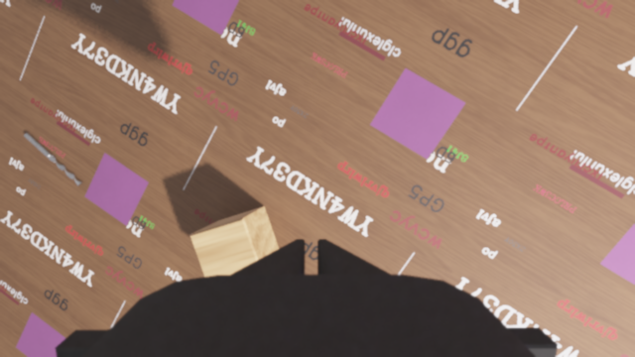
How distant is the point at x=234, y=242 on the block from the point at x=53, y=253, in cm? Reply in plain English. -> It's about 23.2cm.
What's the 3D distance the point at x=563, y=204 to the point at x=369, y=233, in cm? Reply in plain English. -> Around 14.6cm.
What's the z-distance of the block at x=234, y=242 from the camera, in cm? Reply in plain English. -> 22.1cm.
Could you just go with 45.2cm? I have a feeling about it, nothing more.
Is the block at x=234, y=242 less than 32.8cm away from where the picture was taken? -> Yes
